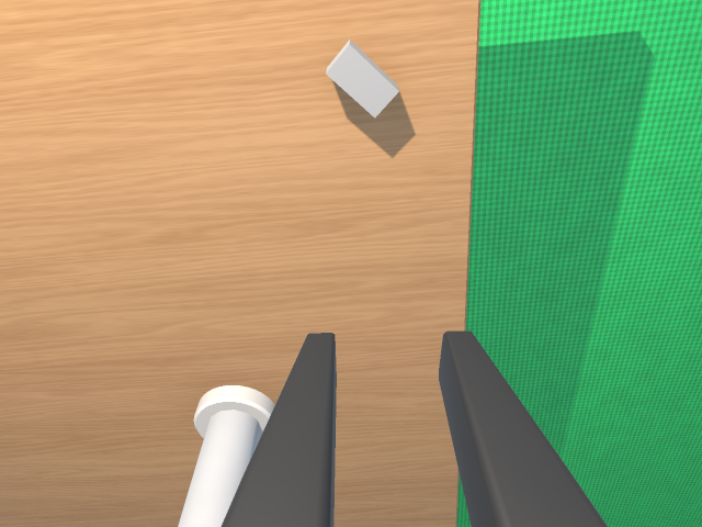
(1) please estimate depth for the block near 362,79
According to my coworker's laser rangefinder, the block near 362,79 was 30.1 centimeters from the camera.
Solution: 30.1 centimeters
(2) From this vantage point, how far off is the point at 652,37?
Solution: 94.2 centimeters
